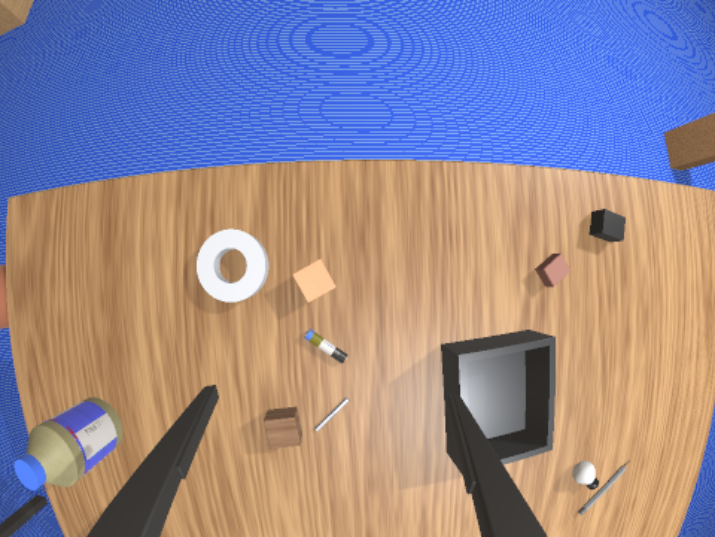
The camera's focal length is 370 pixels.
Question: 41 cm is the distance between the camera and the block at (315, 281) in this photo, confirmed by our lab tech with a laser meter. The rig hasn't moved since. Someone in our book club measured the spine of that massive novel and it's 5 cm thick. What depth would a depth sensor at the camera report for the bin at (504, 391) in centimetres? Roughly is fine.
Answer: Approximately 46 cm.

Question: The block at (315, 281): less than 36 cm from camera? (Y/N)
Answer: N.

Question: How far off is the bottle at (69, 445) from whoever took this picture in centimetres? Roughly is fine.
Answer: Approximately 30 cm.

